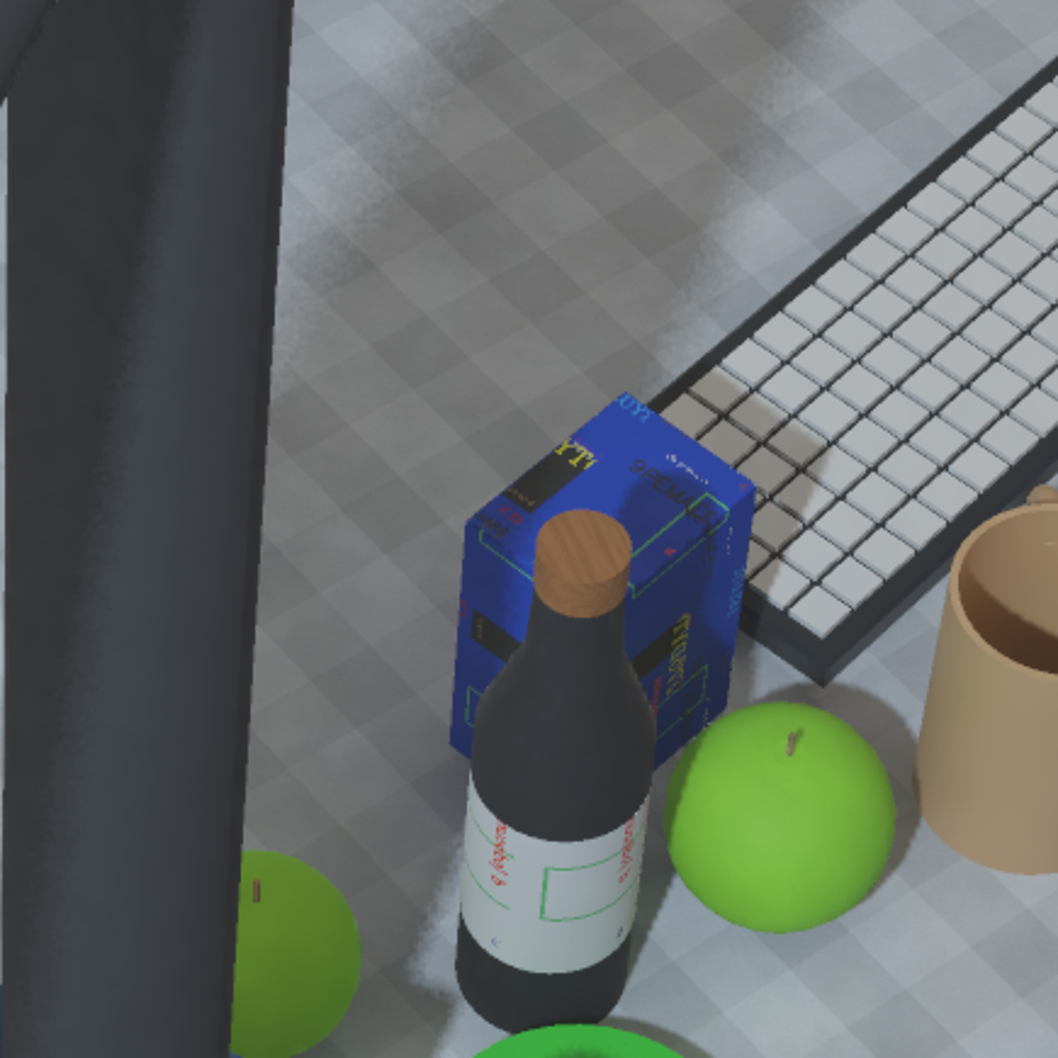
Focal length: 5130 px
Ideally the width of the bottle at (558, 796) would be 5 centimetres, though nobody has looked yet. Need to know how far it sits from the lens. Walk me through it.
Actual span ≈ 5.9 cm
Endpoints: (470, 765), (649, 780)
Span in the image = √((649 − 470)² + (780 − 765)²) = 180 px
Depth = focal length × actual span ÷ span in the image = 5130 × 5.9 ÷ 180 = 168.2 cm
